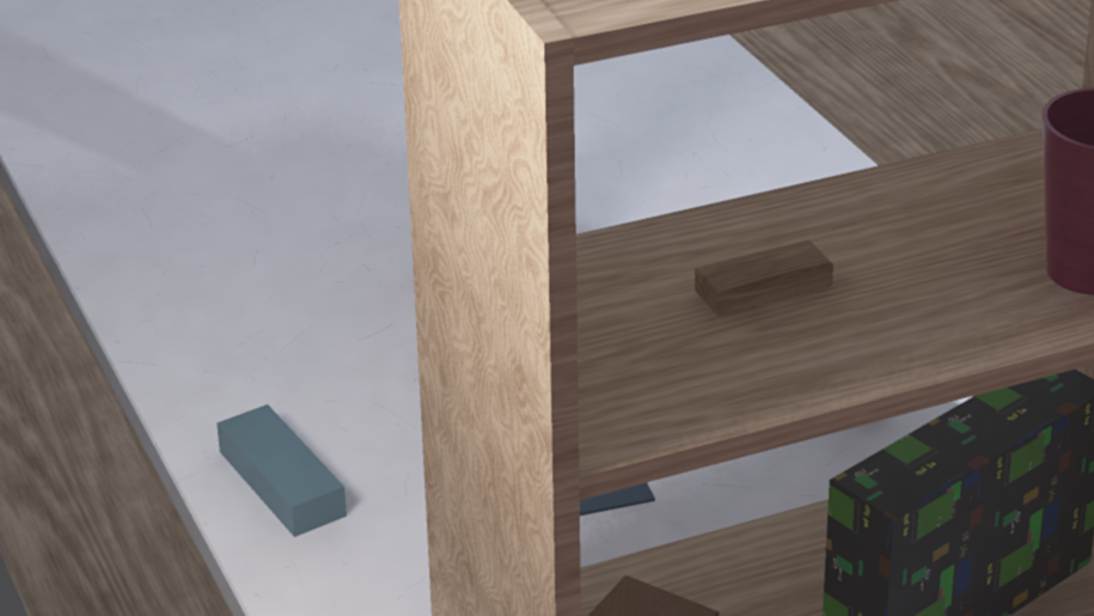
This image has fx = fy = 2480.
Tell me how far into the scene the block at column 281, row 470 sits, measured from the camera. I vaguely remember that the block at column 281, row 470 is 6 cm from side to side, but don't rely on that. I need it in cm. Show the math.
True span: about 5.0 cm
Opposite edges: (255, 492), (306, 447)
Span in pixels = sqrt((306 - 255)^2 + (492 - 447)^2) = 68 px
Distance from the camera = focal length * true span / span in pixels = 2480 * 5.0 / 68 = 182.4 cm
